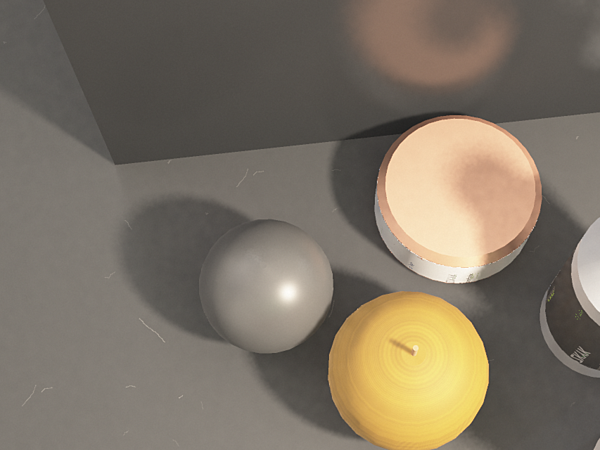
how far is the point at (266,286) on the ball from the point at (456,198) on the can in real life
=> 0.115 m
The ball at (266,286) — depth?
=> 0.505 m
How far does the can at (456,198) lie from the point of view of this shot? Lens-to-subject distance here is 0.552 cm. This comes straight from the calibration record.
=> I think there's been a mix-up: it looks like 0.552 m, not 0.552 cm.
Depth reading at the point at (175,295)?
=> 0.572 m
